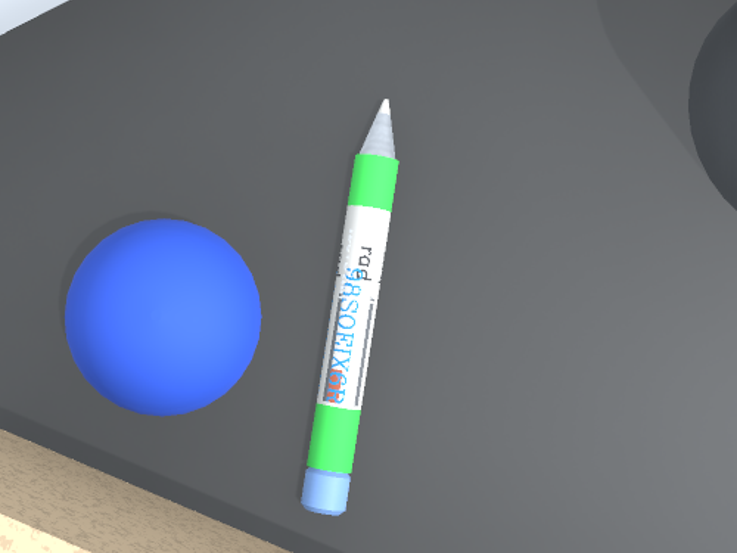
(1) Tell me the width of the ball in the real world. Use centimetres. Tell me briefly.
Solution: In reality, the ball is 3.6cm wide.
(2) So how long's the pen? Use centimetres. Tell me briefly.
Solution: The true length of the pen, not its pixel size, is 8.5cm.
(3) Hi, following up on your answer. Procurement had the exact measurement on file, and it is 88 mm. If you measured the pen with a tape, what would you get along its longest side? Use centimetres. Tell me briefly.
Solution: The span of the pen along its longest direction is 8.8cm.
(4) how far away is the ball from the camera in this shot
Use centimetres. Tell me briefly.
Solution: Seen from the camera, the ball lies at a depth of 22.9cm.
